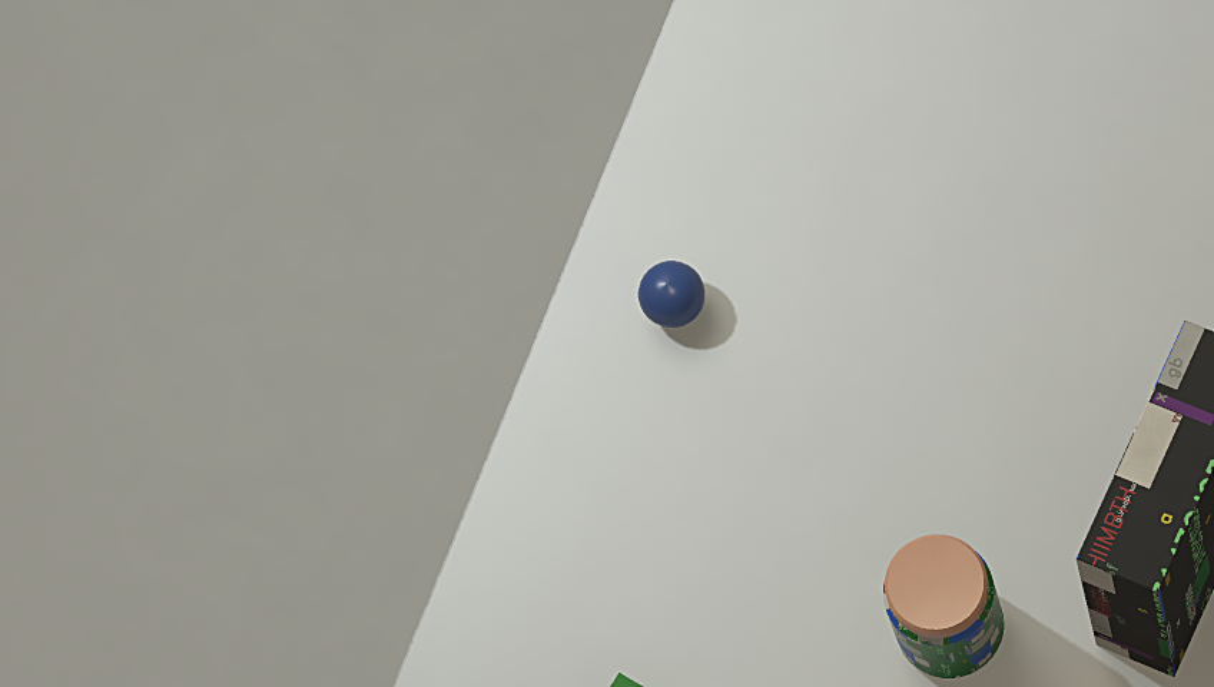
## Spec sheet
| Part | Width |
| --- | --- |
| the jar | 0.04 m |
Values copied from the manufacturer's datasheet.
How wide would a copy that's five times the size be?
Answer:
0.2 m.
